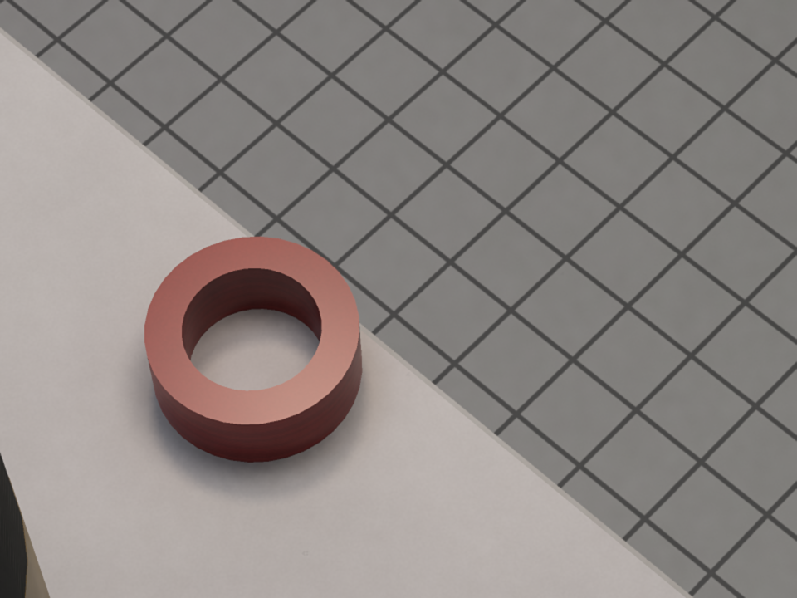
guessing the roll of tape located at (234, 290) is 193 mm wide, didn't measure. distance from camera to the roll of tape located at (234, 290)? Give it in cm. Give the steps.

Real span ~ 4.8 cm
Opposite edges: (150, 370), (359, 328)
Span in the image = sqrt((359 - 150)**2 + (370 - 328)**2) = 213 px
Focal length ~ 2650 px
Distance from the camera = focal length * real span / span in the image = 2650 * 4.8 / 213 = 59.7 cm
